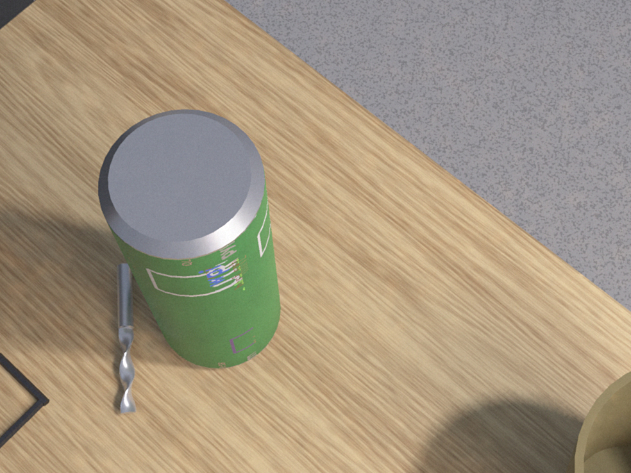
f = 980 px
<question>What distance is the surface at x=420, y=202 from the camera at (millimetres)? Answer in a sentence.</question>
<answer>The surface at x=420, y=202 is at a depth of 454 mm.</answer>
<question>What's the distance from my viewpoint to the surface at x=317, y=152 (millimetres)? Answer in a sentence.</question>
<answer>Along the camera's viewing axis, the surface at x=317, y=152 is 464 mm out.</answer>
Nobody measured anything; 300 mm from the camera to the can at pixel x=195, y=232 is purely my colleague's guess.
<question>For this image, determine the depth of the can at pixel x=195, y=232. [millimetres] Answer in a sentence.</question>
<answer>The depth of the can at pixel x=195, y=232 is 302 mm.</answer>
